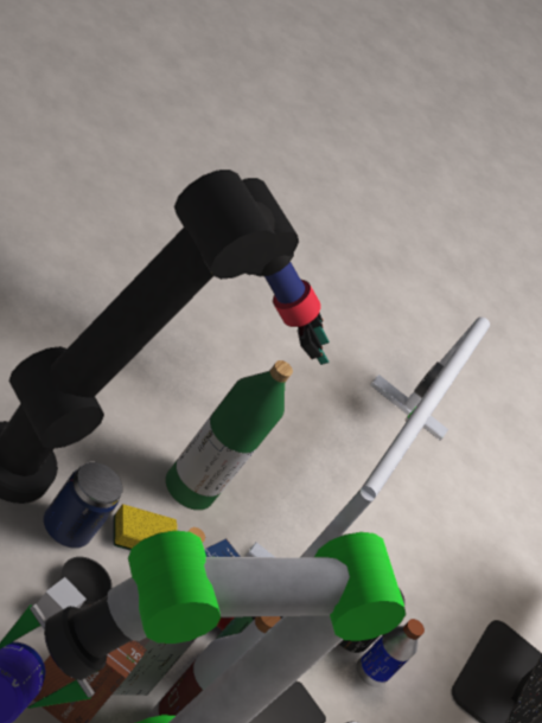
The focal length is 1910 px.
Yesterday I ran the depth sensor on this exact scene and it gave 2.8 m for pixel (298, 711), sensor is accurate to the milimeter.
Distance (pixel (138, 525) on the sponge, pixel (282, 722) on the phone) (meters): 0.36
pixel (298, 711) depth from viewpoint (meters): 2.8
